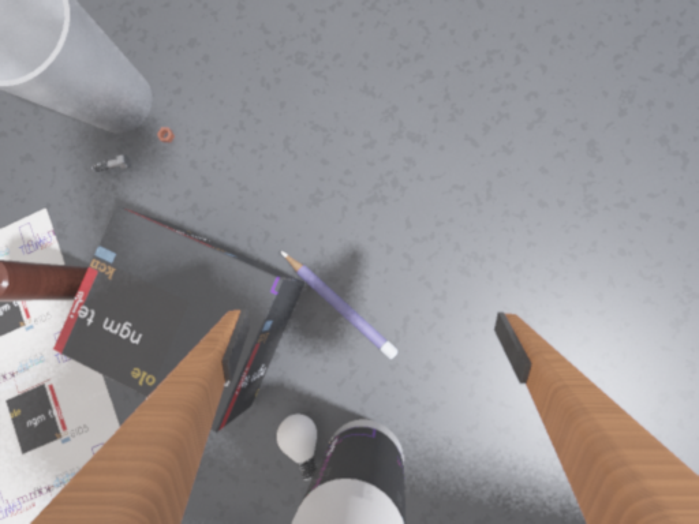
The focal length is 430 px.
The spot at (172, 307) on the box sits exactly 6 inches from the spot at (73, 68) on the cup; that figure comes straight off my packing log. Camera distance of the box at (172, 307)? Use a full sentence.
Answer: The depth of the box at (172, 307) is 10 inches.
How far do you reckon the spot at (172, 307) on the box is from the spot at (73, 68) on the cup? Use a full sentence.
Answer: Going straight from the spot at (172, 307) on the box to the spot at (73, 68) on the cup covers 6 inches.
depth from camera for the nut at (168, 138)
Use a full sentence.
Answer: Relative to the camera, the nut at (168, 138) sits at a depth of 13 inches.
